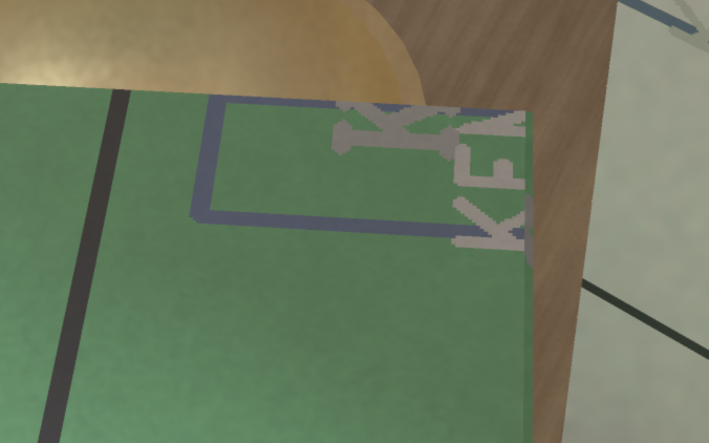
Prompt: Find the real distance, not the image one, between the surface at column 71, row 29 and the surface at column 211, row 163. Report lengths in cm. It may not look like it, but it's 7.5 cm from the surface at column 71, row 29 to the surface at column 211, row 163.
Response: 7.5

